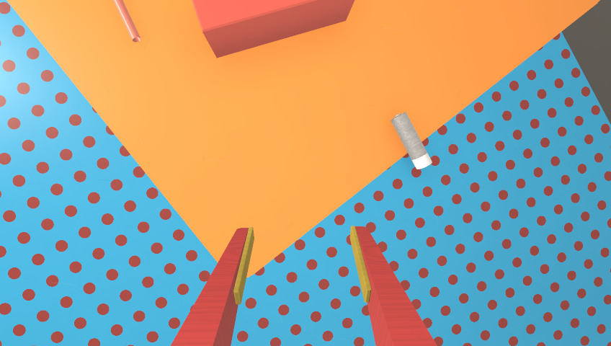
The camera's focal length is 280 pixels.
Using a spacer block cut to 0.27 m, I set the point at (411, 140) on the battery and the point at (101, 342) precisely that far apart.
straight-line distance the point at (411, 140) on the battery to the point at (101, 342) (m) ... 0.27
